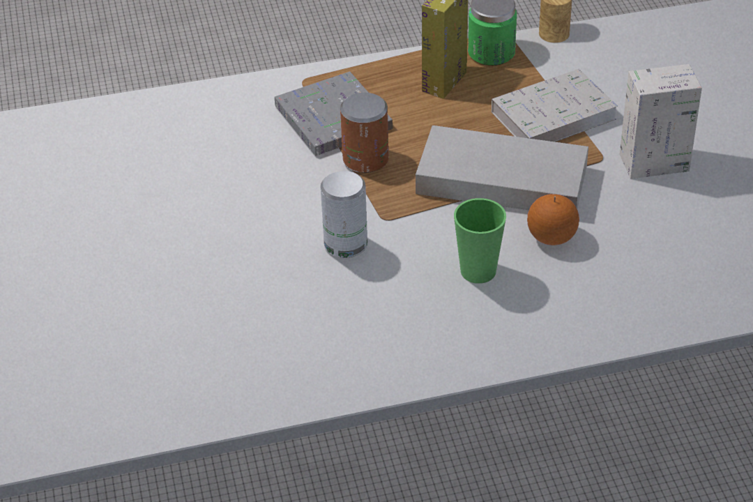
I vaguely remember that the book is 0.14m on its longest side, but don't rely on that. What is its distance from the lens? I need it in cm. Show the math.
Physical size ≈ 17.9 cm
Edge pixels: (504, 126), (603, 92)
Size in pixels = √((603 - 504)² + (126 - 92)²) = 105 px
Focal length ≈ 1550 px
Distance = focal length × physical size / size in pixels = 1550 × 17.9 / 105 = 264.2 cm
